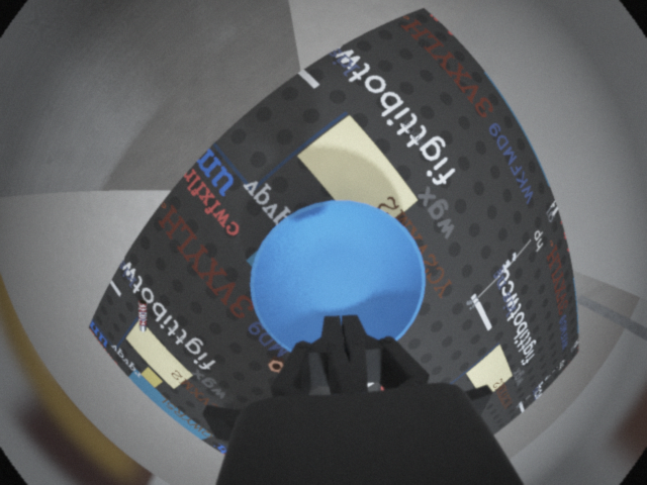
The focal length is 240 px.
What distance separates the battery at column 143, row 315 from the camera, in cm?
22.4 centimetres

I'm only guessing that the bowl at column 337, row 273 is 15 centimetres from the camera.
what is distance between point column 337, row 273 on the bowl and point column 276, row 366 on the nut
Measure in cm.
13.2 centimetres

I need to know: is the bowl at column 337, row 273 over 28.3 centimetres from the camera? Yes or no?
no

